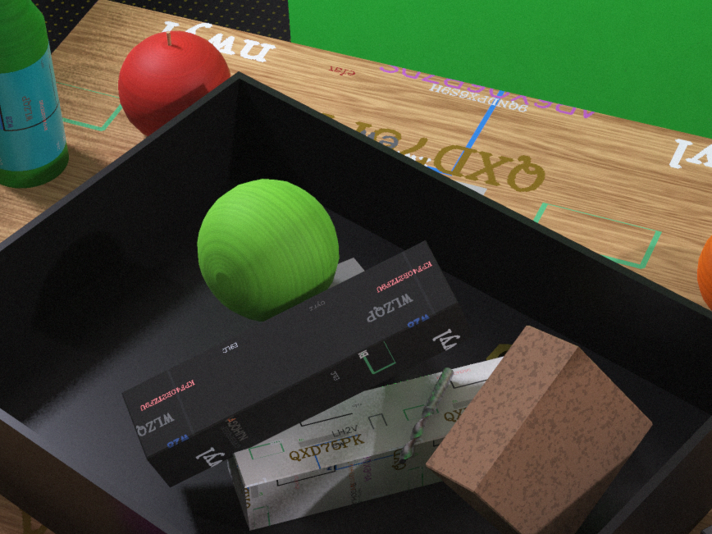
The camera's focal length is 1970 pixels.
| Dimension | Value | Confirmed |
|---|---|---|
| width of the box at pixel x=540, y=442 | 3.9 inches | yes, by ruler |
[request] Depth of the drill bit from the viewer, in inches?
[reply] 48.4
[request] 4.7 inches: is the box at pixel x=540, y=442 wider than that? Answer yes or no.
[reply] no
